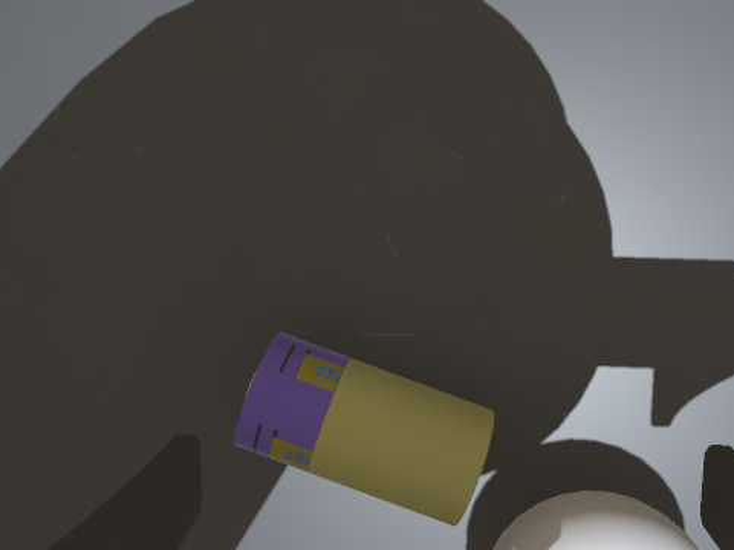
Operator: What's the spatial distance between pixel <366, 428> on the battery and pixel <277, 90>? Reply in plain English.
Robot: It comes to 7.6 cm.
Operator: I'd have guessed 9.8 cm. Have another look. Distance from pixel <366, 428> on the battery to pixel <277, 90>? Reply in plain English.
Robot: It comes to 7.6 cm.
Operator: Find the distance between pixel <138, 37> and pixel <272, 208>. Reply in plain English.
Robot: It's about 4.8 cm.
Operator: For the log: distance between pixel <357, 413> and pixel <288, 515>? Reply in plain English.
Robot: ~4.6 cm
